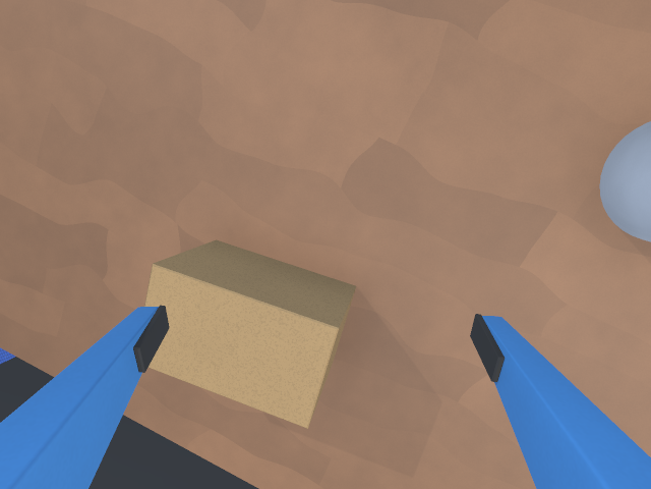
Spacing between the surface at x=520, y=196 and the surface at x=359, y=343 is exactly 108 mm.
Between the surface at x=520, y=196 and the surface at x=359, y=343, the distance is 108 mm.
